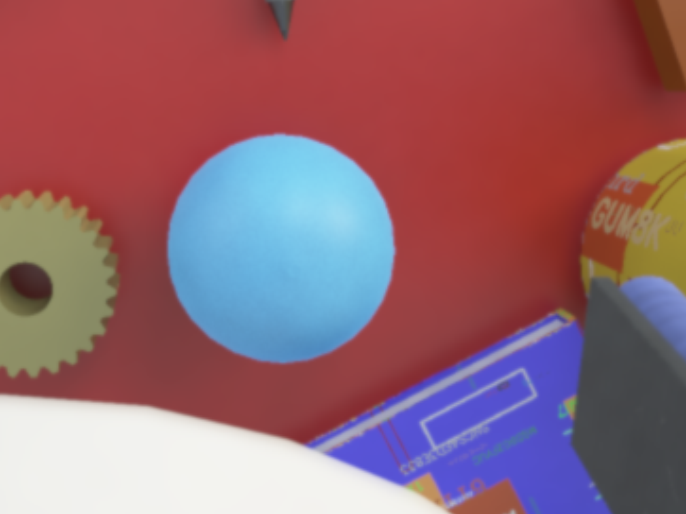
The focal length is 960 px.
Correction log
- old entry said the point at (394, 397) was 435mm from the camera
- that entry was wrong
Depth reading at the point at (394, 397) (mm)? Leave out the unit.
285
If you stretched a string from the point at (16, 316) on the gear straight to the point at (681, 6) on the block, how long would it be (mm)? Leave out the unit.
196
